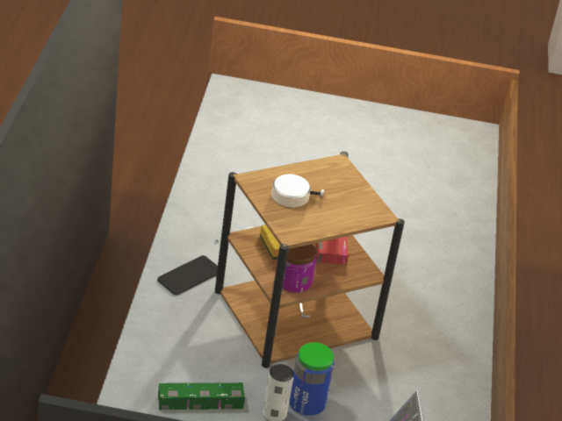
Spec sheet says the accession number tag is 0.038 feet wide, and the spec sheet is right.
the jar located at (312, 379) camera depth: 9.9 feet
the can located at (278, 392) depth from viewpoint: 9.8 feet
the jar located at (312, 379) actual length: 0.5 feet
